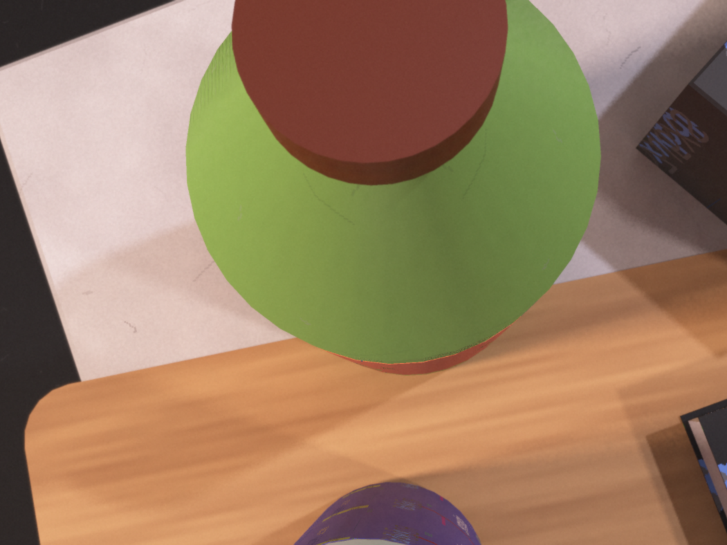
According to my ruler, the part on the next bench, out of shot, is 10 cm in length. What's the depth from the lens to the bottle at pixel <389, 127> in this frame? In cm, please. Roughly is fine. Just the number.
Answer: 12
